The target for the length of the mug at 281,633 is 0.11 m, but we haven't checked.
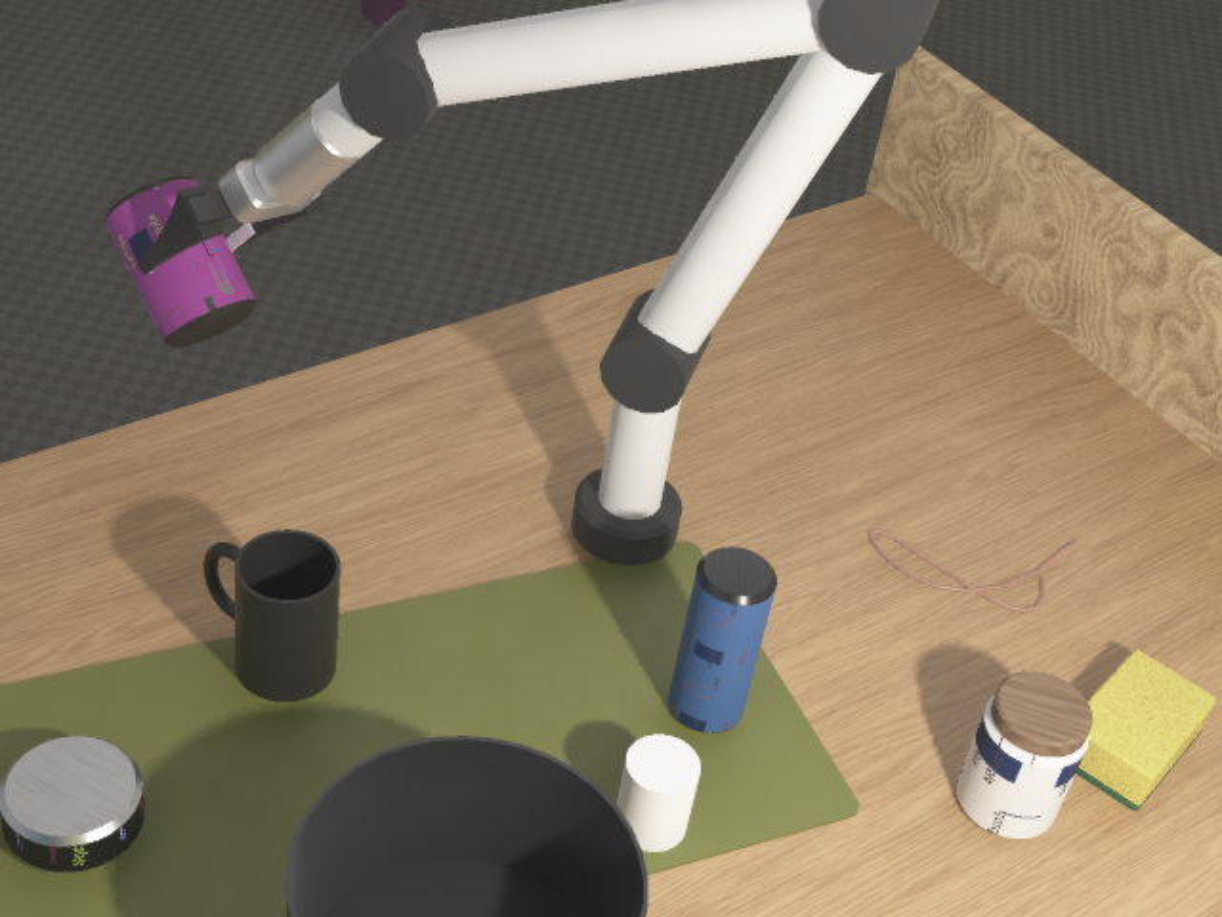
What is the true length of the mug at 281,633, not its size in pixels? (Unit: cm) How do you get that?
Depth: about 124.3 cm
Opposite edges: (264, 533), (301, 701)
Span in the image = sqrt((301 - 264)^2 + (701 - 533)^2) = 172 px
Focal length: about 1860 px
Real span = depth * span in the image / focal length = 124.3 * 172 / 1860 = 11.5 cm
